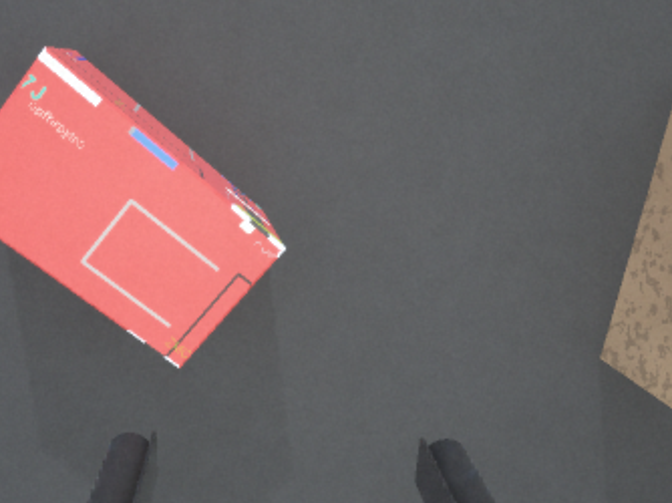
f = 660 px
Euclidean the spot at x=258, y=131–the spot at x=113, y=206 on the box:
64 mm.
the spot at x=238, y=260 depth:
163 mm.
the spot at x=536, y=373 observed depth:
251 mm.
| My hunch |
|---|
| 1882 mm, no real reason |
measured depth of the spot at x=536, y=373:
251 mm.
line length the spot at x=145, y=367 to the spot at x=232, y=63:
102 mm.
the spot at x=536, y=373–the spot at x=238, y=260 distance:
138 mm.
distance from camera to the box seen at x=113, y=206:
153 mm.
